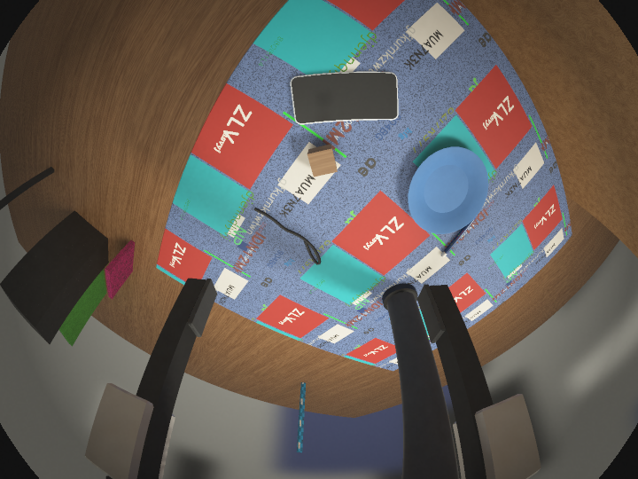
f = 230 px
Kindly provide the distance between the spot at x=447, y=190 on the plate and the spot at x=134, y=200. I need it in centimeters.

188.6 cm

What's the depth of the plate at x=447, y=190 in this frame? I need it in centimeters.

37.4 cm

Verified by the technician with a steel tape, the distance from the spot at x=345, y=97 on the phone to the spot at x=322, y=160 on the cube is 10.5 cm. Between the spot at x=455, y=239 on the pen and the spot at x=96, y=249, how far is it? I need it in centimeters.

246.4 cm

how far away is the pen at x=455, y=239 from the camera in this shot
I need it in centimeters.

42.8 cm

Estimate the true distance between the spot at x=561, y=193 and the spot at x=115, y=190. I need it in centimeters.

239.3 cm

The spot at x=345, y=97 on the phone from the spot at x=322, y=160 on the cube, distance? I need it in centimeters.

10.5 cm

